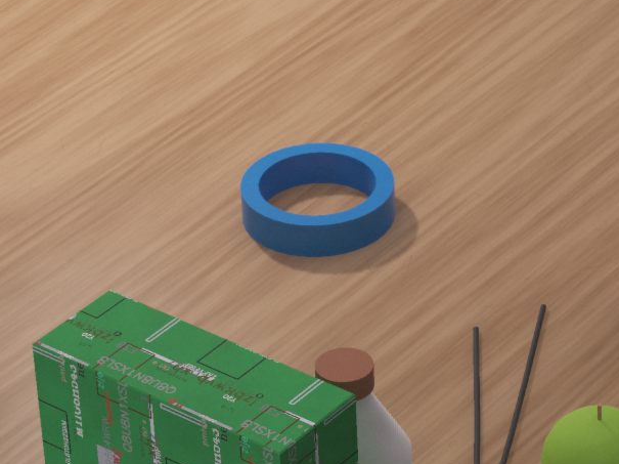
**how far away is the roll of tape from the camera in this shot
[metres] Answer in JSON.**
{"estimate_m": 2.02}

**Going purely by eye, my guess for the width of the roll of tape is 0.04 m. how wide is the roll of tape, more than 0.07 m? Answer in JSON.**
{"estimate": true}

